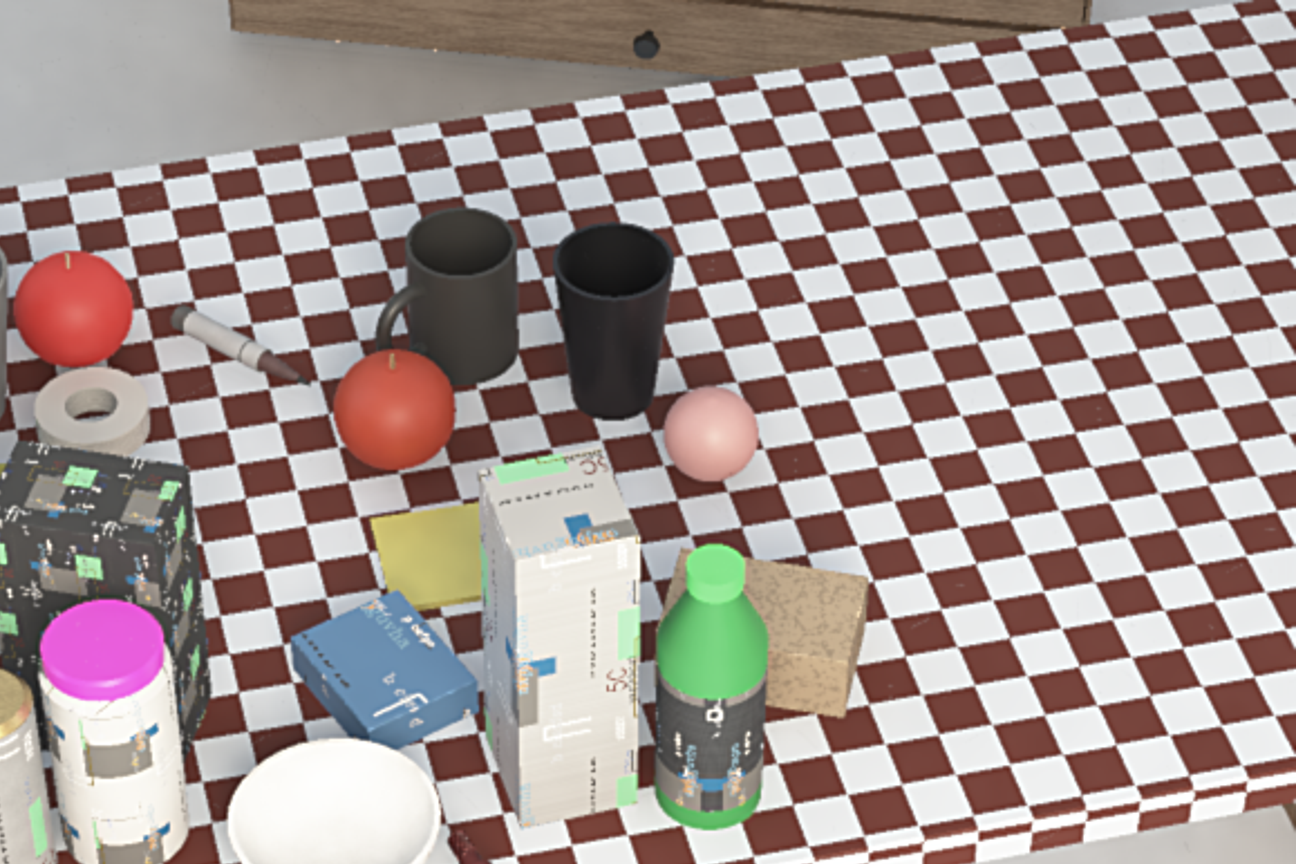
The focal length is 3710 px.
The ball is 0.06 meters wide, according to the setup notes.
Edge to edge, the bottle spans 0.06 meters.
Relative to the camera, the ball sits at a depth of 2.36 meters.
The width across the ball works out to 0.06 meters.
